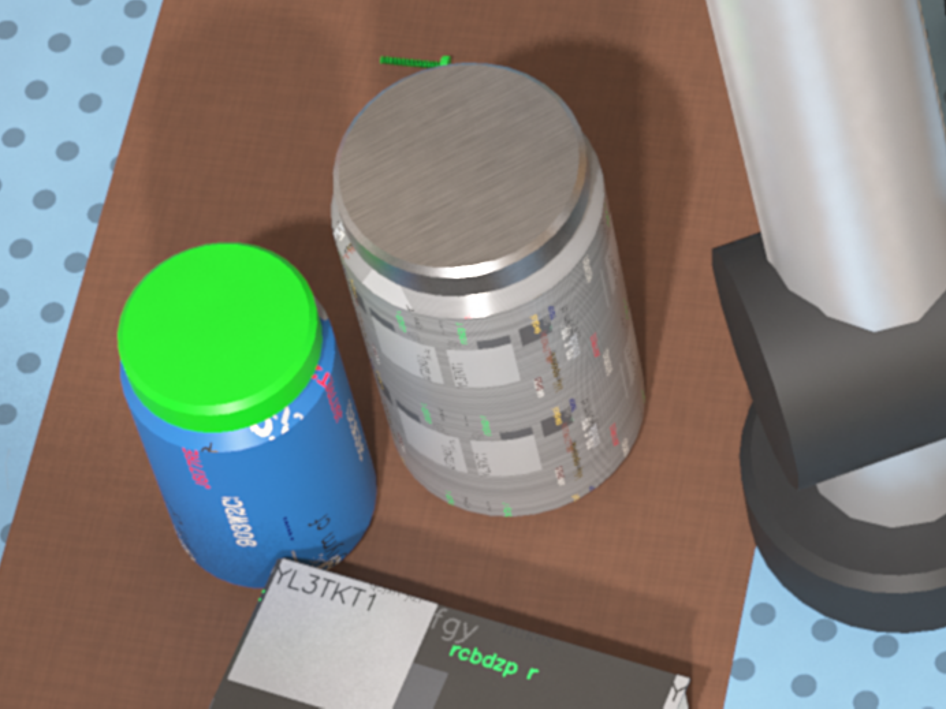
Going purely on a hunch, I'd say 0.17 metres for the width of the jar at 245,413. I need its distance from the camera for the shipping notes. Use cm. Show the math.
Physical span ≈ 6.5 cm
Edge pixels: (143, 443), (347, 382)
Span in pixels = √((347 − 143)² + (443 − 382)²) = 213 px
Focal length ≈ 4990 px
Depth = focal length × physical span ÷ span in pixels = 4990 × 6.5 ÷ 213 = 152.3 cm
